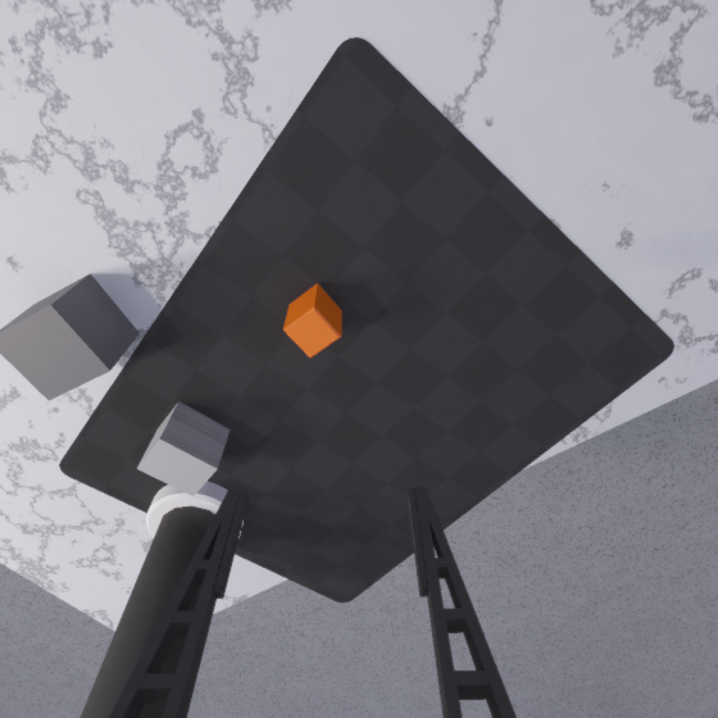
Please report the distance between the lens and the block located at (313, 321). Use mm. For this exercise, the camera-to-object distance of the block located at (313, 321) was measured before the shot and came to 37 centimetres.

370

